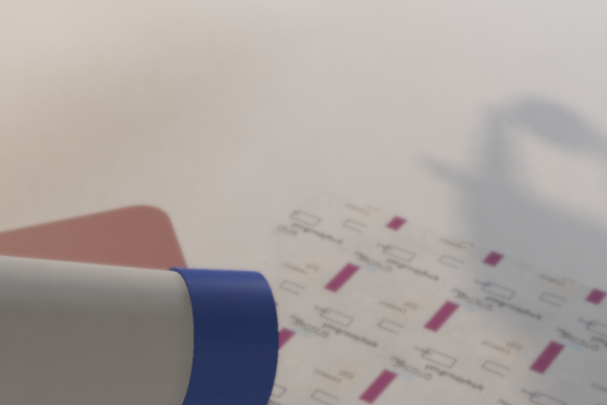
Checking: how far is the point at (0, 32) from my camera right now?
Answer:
Roughly 105.6 centimetres.
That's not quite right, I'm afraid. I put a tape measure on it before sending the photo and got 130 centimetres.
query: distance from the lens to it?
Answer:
Depth: 130 centimetres.
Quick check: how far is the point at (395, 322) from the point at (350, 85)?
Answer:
I get 25.7 centimetres.
